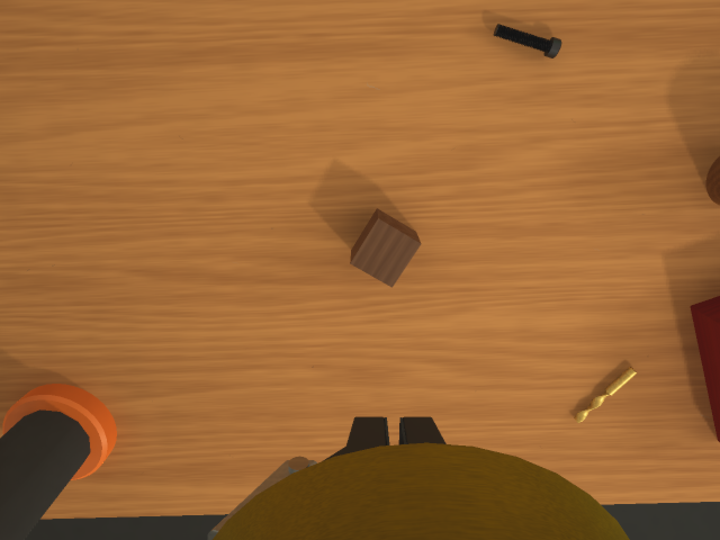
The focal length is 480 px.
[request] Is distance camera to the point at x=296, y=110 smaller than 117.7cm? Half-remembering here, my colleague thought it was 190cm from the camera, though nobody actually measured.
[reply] Yes.
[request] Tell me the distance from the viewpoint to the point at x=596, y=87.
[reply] The point at x=596, y=87 sits 33.7cm from the camera.
